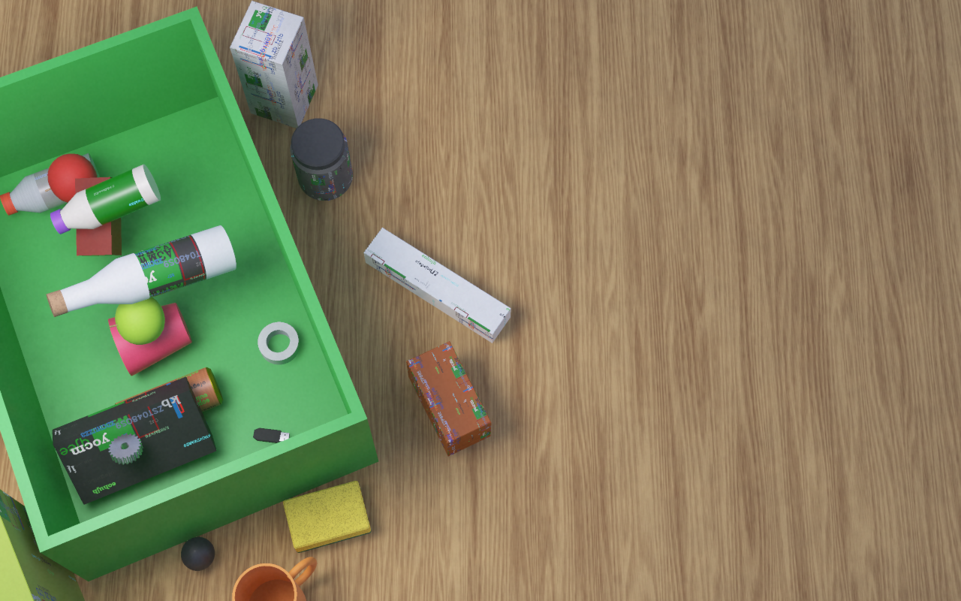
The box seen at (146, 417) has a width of 0.1 m.
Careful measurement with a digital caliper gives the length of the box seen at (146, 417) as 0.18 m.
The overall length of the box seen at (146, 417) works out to 0.18 m.
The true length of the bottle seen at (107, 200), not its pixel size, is 0.14 m.
